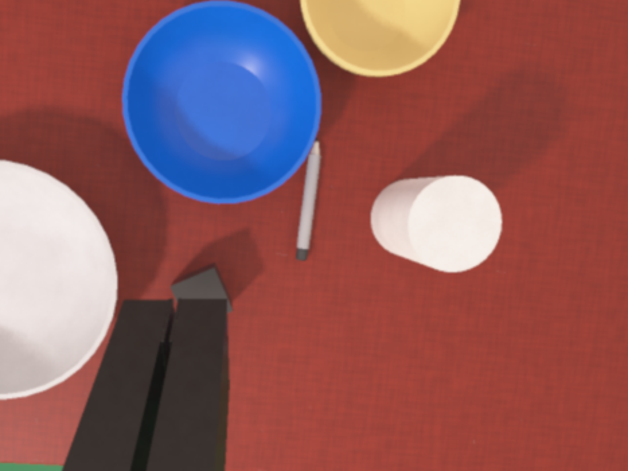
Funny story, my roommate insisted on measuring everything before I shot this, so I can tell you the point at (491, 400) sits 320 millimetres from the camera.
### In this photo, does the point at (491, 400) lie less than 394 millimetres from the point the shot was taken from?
yep

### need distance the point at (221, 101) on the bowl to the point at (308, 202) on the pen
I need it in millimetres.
around 67 millimetres

